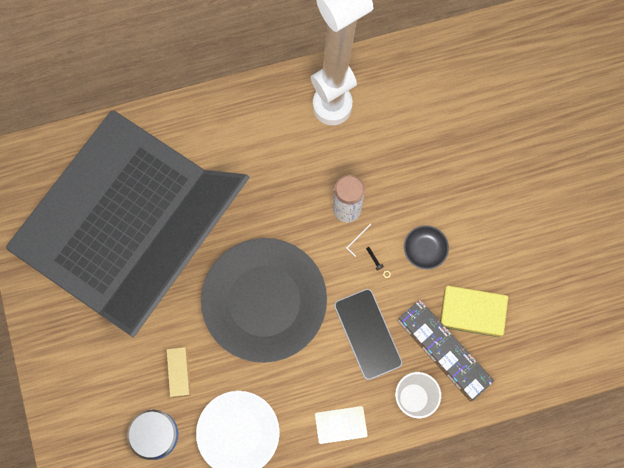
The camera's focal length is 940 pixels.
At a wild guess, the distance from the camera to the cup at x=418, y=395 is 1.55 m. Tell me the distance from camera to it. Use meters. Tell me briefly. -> It's about 1.67 m away.
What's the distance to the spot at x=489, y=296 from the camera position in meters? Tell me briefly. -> 1.68 m or so.
